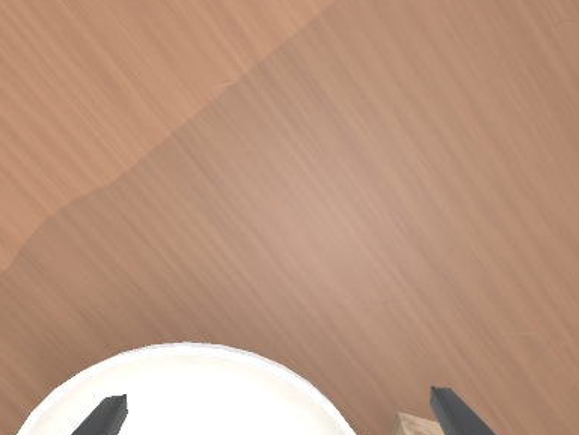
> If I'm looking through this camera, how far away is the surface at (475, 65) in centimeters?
~21.7 centimeters
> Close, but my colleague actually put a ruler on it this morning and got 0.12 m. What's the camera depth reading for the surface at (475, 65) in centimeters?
12 centimeters
